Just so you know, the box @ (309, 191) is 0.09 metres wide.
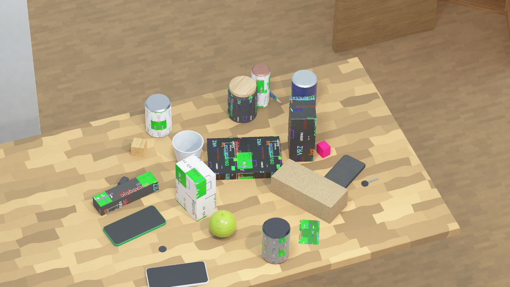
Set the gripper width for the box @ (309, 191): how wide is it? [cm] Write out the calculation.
True span = 9.0 cm (given)
There's nothing to calculate: the width is 9.0 cm.
